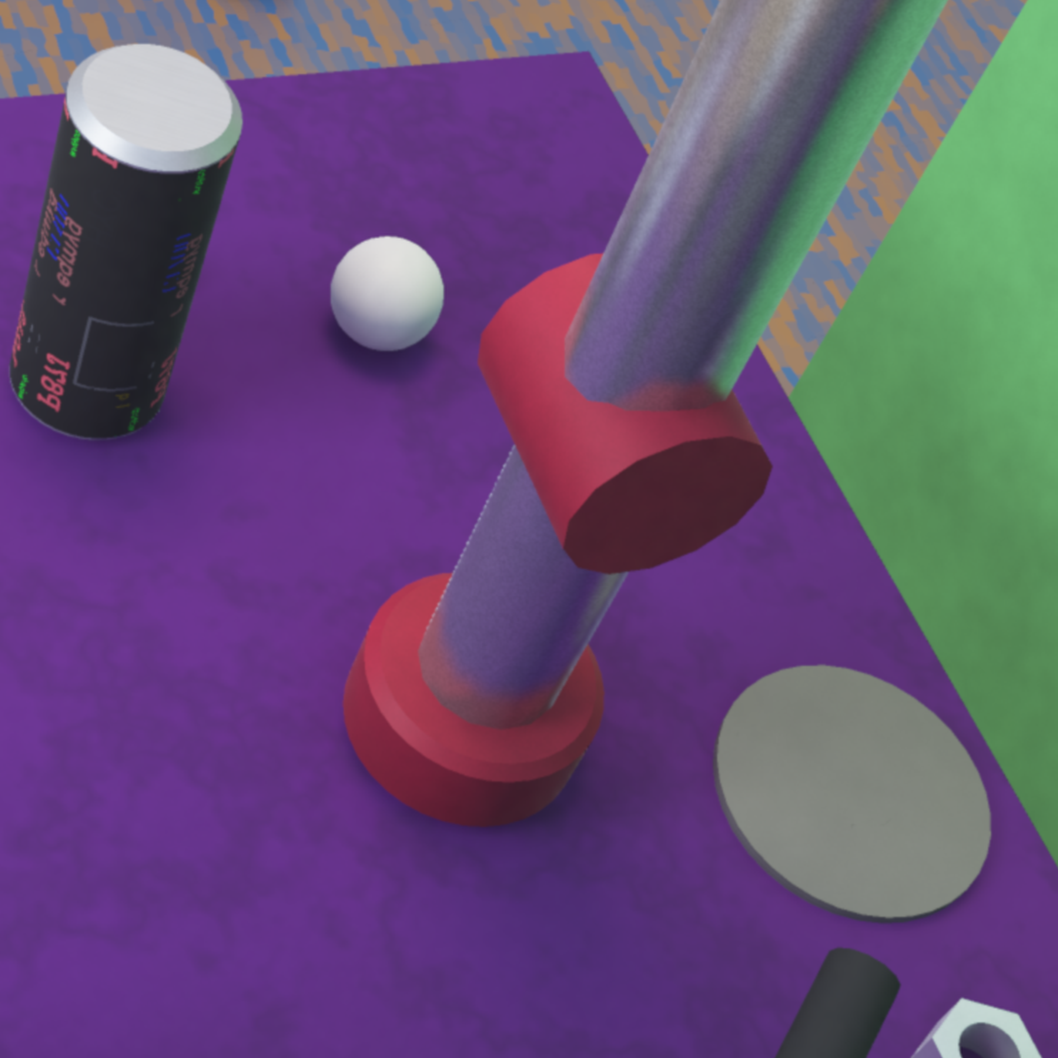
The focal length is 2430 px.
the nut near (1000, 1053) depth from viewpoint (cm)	74.2
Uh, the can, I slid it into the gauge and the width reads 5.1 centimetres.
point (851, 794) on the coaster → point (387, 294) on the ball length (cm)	22.8
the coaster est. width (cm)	9.4
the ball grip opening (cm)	3.8
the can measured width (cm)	5.1
